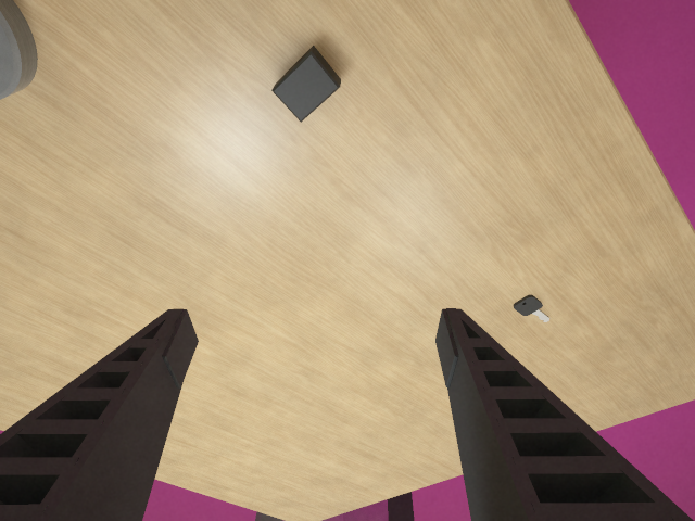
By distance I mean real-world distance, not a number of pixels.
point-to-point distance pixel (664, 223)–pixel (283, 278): 14.5 inches
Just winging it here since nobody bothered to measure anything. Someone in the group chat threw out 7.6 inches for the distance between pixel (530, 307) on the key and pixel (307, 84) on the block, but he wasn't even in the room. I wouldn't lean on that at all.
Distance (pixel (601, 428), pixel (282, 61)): 26.8 inches
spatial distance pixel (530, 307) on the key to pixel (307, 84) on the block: 13 inches
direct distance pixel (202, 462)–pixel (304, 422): 10.2 inches
